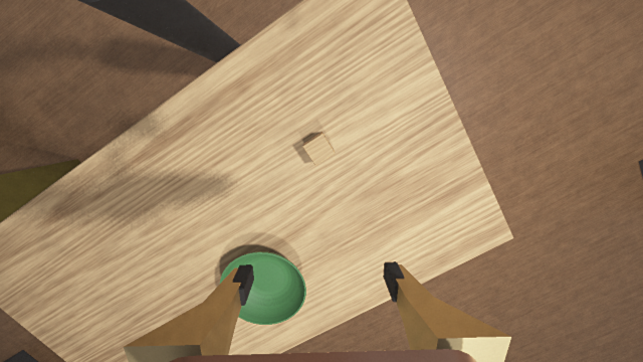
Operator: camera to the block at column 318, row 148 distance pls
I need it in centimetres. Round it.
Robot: 36 centimeters
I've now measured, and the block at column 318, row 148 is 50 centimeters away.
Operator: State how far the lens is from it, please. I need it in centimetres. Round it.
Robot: 50 centimeters
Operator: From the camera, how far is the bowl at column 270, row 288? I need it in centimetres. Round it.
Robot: 65 centimeters
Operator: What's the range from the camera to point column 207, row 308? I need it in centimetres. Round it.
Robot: 13 centimeters
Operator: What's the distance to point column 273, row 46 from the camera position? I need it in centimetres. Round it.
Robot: 49 centimeters
